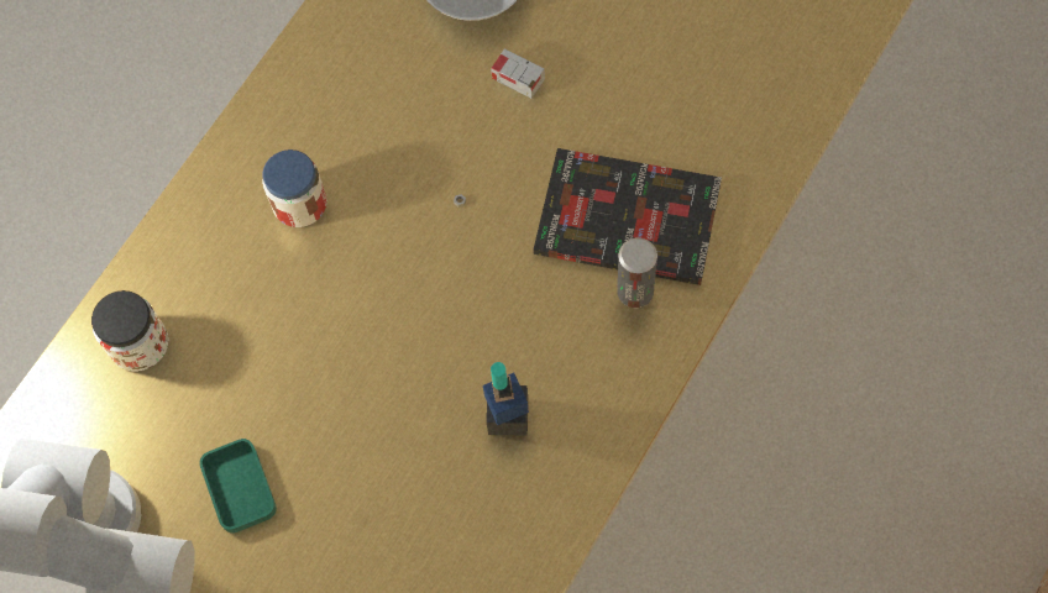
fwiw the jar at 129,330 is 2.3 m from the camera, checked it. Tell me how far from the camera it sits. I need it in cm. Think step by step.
Depth = 230.0 cm (as stated)
Answer: 230.0 cm
